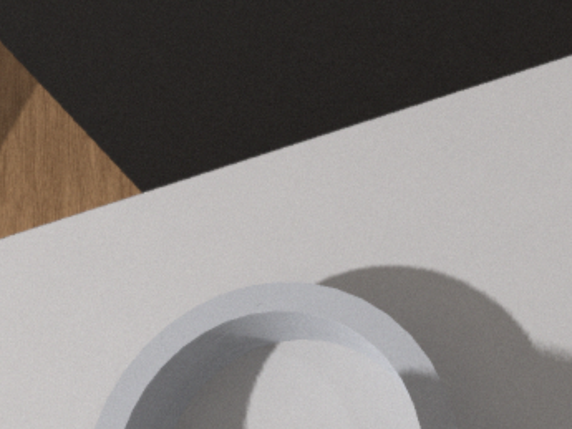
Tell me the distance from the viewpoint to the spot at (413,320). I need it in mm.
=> I'd say 176 millimeters.
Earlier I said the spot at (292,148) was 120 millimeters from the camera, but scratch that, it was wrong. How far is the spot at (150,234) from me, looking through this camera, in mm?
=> 218 millimeters, roughly.
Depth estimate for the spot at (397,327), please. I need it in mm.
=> The spot at (397,327) sits about 152 millimeters away.
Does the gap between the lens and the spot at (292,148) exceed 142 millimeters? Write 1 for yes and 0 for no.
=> 1
